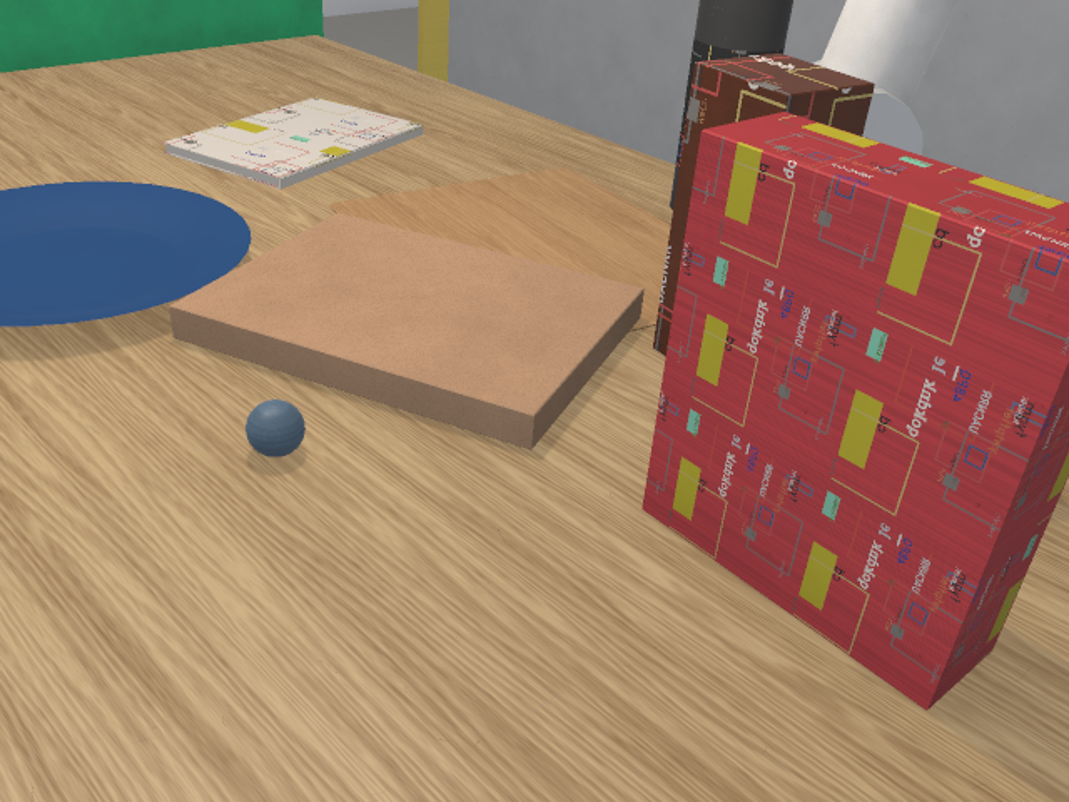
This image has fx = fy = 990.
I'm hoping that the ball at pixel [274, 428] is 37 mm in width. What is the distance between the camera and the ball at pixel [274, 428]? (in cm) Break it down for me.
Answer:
Actual size: about 3.0 cm
Edge pixels: (246, 428), (304, 428)
Size in pixels = 304 - 246 = 58 px
Distance = focal length * actual size / size in pixels = 990 * 3.0 / 58 = 51.2 cm
